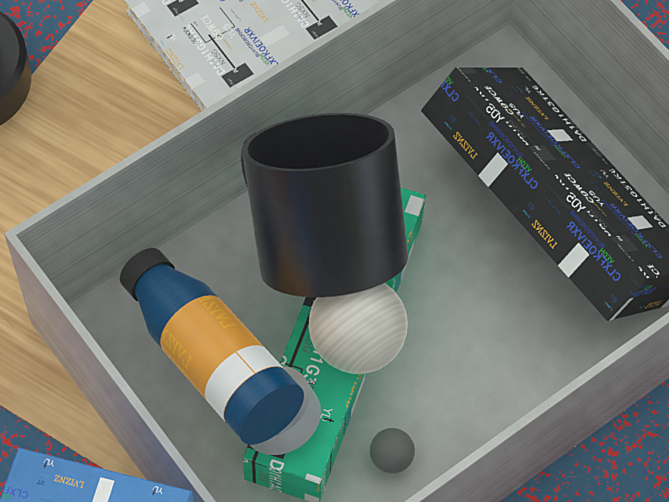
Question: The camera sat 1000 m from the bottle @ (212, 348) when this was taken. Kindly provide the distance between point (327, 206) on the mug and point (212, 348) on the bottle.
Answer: Approx. 100 millimetres

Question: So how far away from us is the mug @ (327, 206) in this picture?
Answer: Approx. 1008 millimetres

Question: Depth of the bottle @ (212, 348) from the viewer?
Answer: About 1012 millimetres, going by the photo. Is 1000 m a typo?

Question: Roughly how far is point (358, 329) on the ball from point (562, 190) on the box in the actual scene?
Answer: Approx. 154 millimetres

